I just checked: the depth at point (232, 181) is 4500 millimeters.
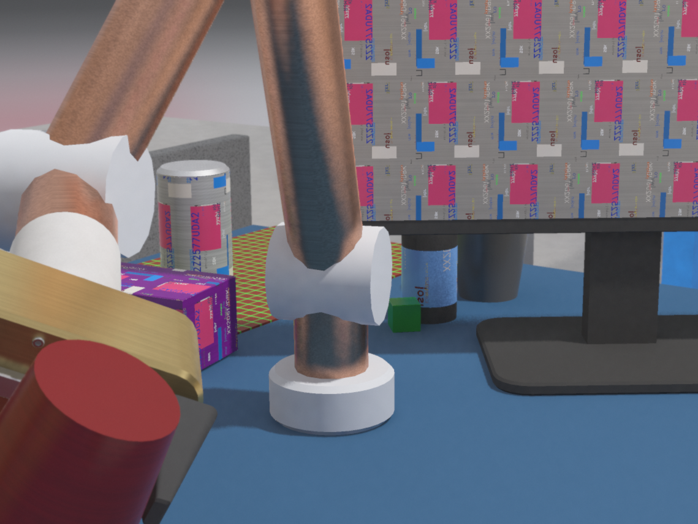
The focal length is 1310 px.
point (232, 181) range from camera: 4500 millimeters
